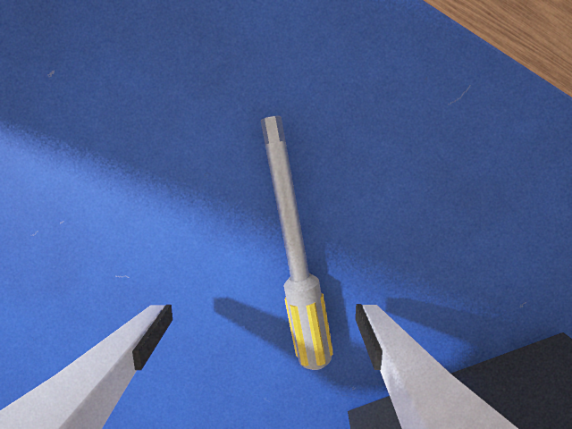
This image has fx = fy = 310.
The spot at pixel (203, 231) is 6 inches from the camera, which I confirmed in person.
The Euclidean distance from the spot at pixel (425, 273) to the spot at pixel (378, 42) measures 4 inches.
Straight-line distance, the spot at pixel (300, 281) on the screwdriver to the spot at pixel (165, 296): 3 inches.
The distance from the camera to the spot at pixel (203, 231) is 6 inches.
